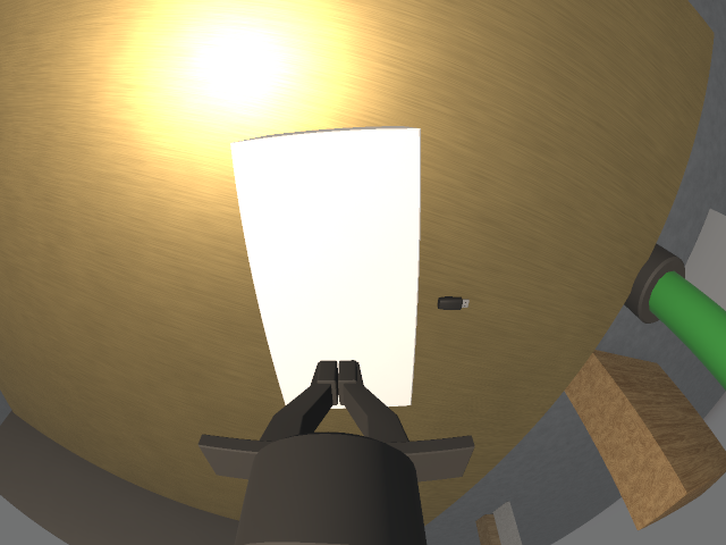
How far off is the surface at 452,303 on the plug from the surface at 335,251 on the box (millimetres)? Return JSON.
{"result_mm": 141}
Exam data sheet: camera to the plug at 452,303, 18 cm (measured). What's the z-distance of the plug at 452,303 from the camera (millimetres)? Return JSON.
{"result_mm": 180}
